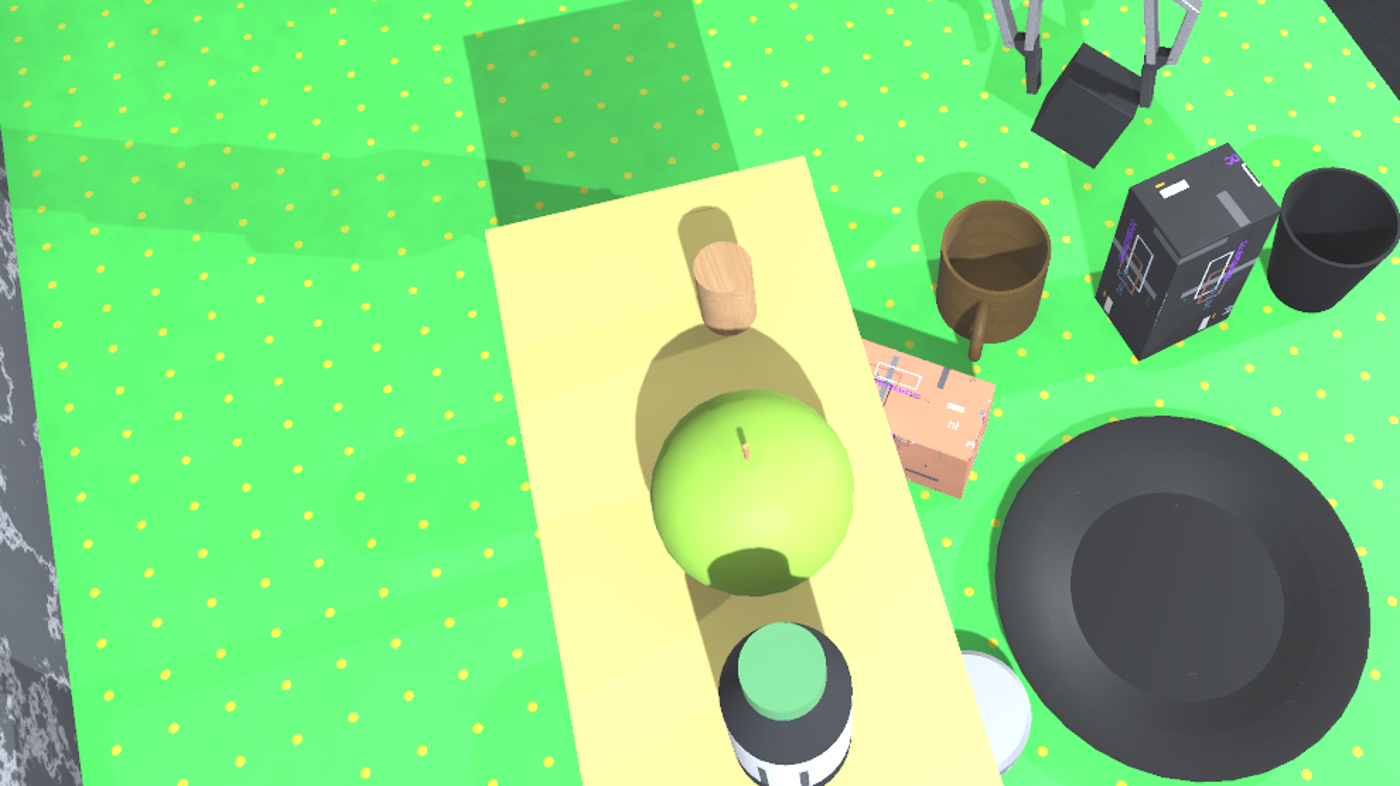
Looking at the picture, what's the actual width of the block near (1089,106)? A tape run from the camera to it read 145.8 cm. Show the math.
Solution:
Distance from the camera = 145.8 cm (your figure)
Endpoints: (1054, 84), (1124, 127)
Size in the image = sqrt((1124 - 1054)^2 + (127 - 84)^2) = 82 px
Focal length: about 1450 px
Actual size = distance from the camera * size in the image / focal length = 145.8 * 82 / 1450 = 8.2 cm
